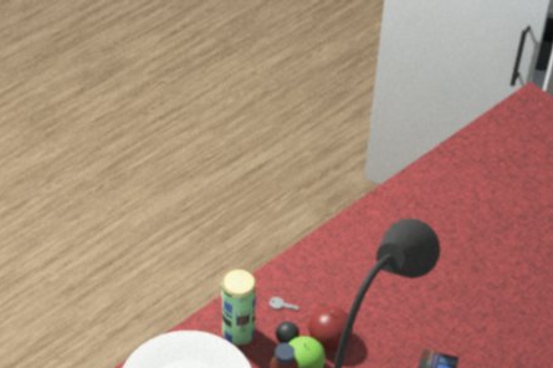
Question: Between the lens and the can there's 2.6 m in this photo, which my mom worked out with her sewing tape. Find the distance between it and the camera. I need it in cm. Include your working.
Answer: Distance = 260.0 cm (as stated)
No estimate is needed, so the answer is 260.0 cm.
